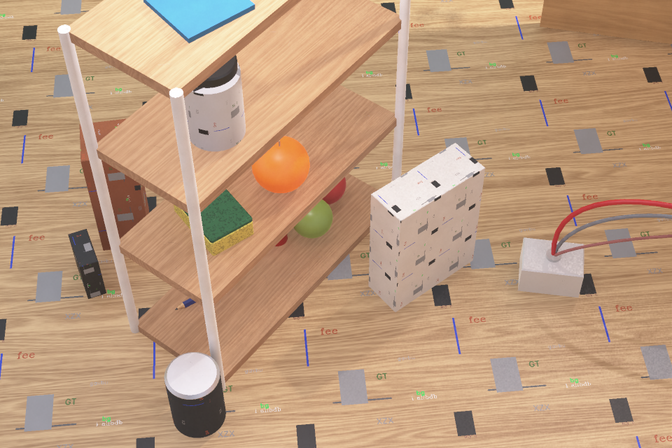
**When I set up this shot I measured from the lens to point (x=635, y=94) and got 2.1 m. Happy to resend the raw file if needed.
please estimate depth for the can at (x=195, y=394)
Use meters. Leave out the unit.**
1.58

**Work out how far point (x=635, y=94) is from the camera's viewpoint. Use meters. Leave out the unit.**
2.1

